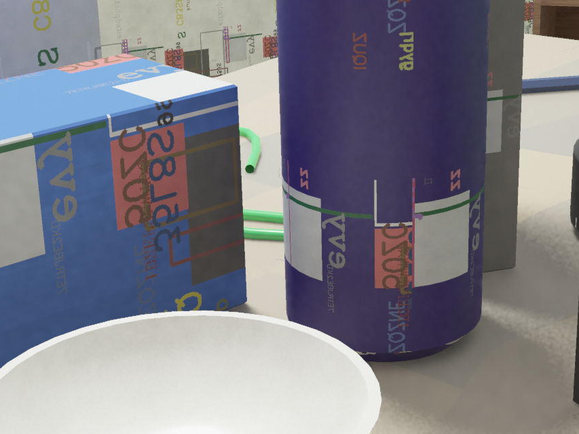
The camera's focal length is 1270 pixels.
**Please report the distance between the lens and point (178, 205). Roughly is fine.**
39 centimetres

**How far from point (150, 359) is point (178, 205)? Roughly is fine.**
6 centimetres

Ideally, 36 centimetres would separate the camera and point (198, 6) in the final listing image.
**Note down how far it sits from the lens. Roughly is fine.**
351 centimetres

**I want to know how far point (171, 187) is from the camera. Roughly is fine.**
39 centimetres

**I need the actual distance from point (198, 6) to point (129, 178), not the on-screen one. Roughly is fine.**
319 centimetres

